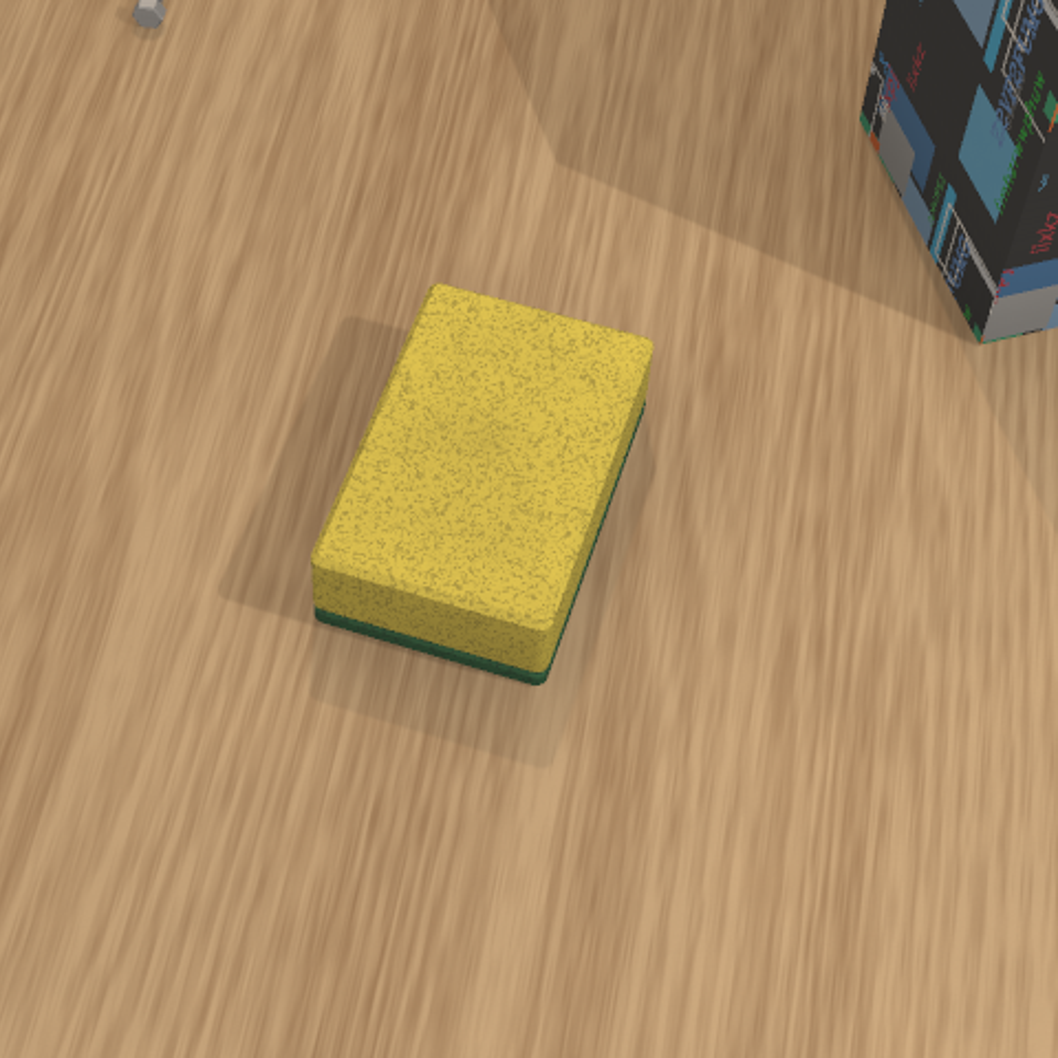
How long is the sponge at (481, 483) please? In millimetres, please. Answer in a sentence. That's around 106 millimeters.
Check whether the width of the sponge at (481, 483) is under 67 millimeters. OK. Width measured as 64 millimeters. Yes.
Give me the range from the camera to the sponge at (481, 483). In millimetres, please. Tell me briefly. 585 millimeters.
